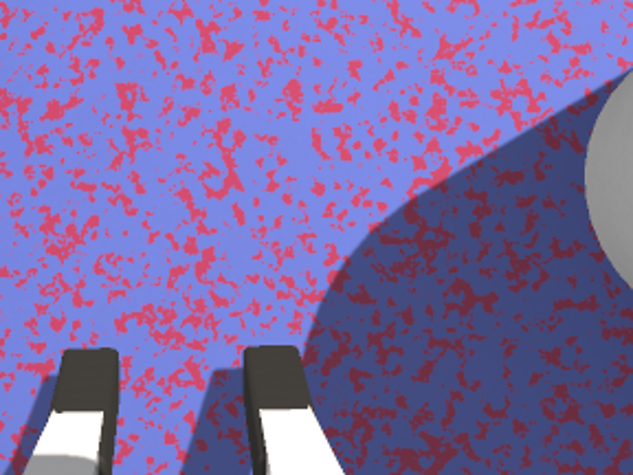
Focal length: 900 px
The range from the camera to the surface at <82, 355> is 13.6 cm.
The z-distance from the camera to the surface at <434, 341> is 15.8 cm.
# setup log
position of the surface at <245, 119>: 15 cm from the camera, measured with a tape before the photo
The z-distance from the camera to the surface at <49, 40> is 14.9 cm.
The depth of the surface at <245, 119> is 15 cm.
